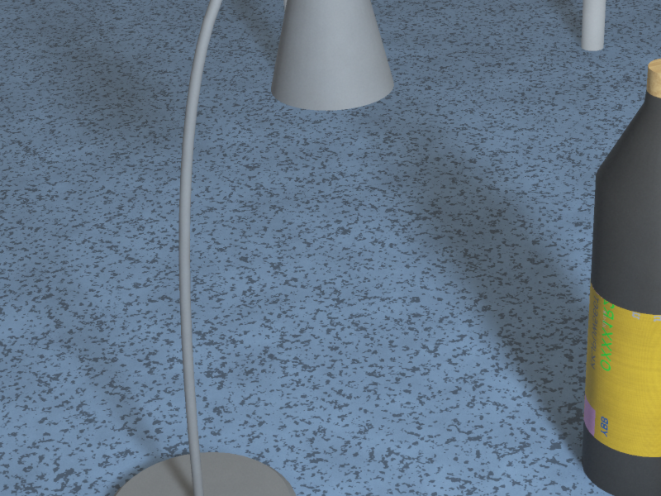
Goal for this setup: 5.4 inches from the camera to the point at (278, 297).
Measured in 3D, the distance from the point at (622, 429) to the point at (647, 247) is 5.7 inches.
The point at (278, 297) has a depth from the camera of 49.9 inches.
